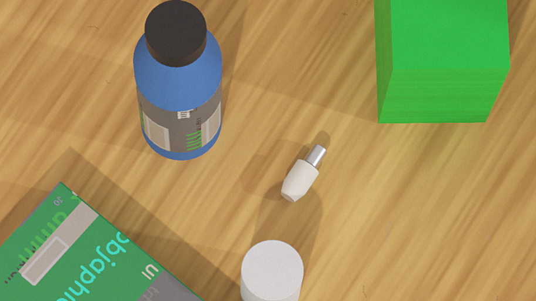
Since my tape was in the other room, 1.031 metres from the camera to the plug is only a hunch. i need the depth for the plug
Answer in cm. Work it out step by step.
Real size ≈ 1.4 cm
Endpoints: (293, 165), (314, 179)
Size in pixels = sqrt((314 - 293)^2 + (179 - 165)^2) = 25 px
Focal length ≈ 1790 px
Depth = focal length * real size / size in pixels = 1790 * 1.4 / 25 = 100.2 cm
